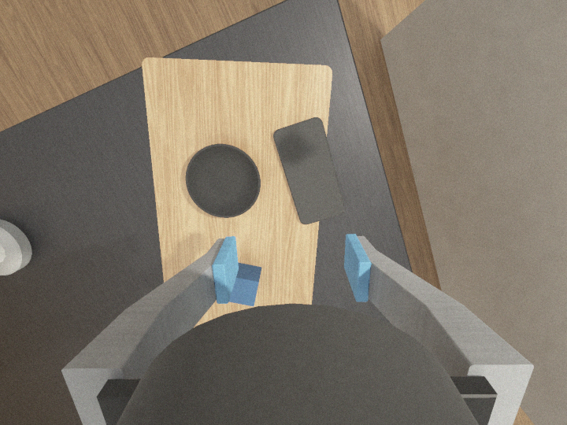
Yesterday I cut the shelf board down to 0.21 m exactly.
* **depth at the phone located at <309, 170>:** 0.4 m
